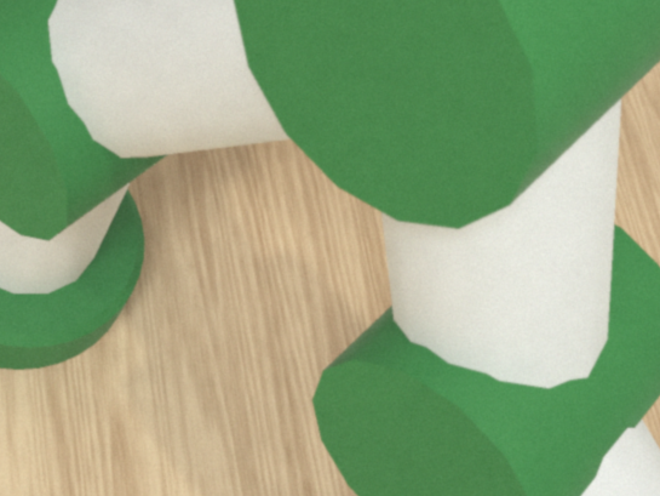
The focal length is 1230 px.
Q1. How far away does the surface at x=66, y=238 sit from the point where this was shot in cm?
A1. about 46 centimeters

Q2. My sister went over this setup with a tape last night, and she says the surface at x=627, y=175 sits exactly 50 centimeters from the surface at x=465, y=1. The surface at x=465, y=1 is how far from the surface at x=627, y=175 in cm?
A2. 50 centimeters

